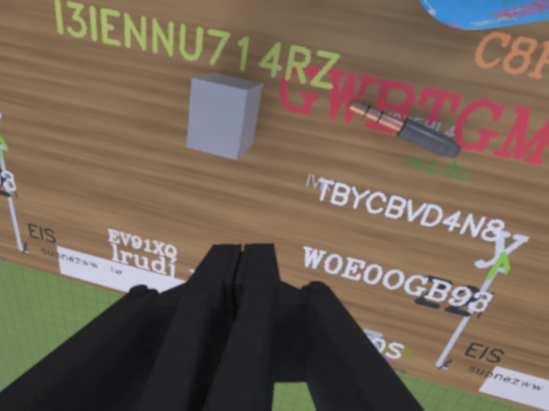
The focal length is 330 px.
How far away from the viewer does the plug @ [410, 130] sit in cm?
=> 16.8 centimeters.
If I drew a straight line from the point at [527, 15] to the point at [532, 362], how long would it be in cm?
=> 23.4 centimeters.
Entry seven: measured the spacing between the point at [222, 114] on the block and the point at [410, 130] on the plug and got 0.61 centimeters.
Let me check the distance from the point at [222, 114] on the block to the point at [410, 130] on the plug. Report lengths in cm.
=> About 9.5 centimeters, going by the photo. Is 0.61 centimeters a typo?
